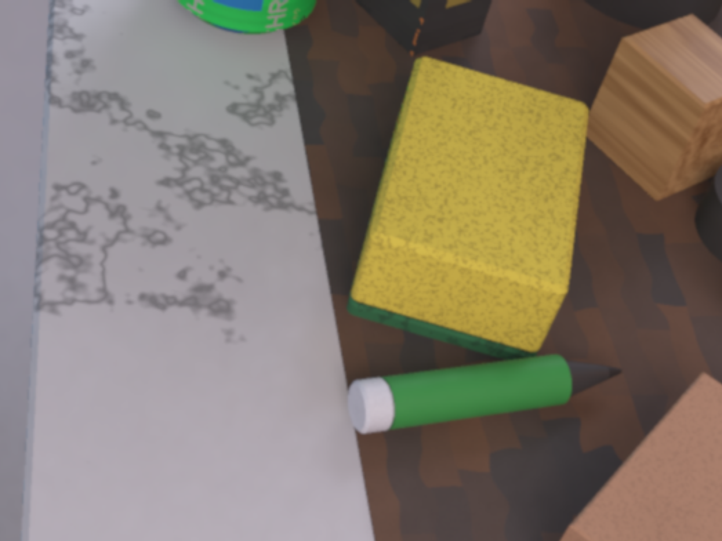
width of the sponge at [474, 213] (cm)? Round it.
6 centimetres
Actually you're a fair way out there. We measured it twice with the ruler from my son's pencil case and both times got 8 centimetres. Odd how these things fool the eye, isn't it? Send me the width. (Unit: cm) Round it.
8 centimetres
